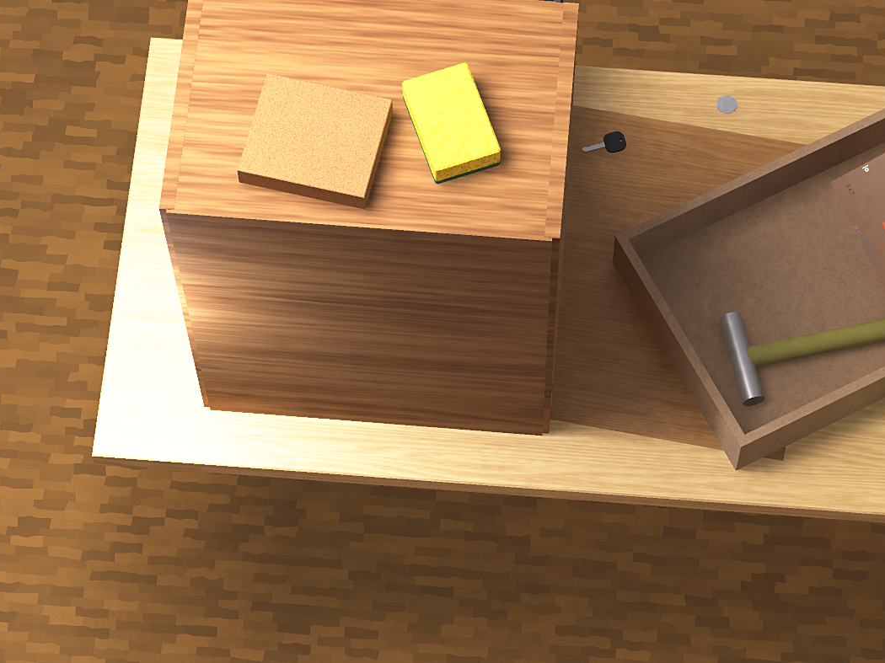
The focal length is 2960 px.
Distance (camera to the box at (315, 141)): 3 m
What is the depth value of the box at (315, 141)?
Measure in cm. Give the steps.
Distance ≈ 300.0 cm (as stated)
Answer: 300.0 cm
